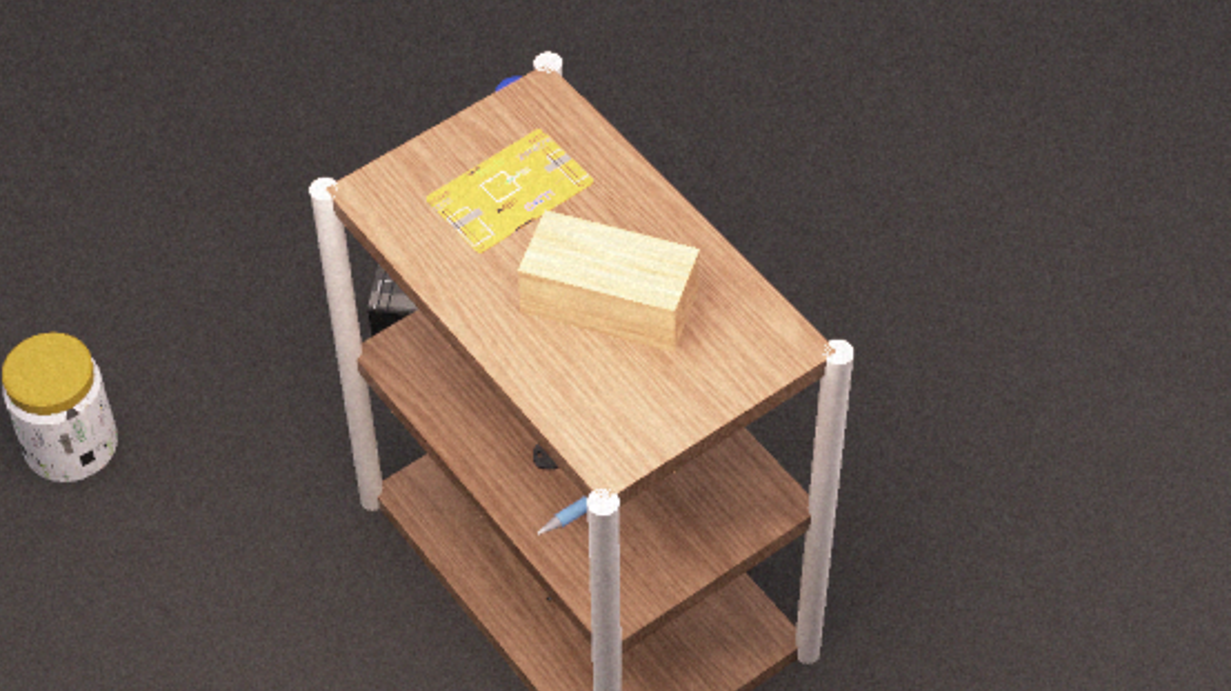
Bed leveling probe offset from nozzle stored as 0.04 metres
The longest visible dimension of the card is 0.08 metres.
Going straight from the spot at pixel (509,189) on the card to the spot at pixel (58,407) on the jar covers 0.41 metres.
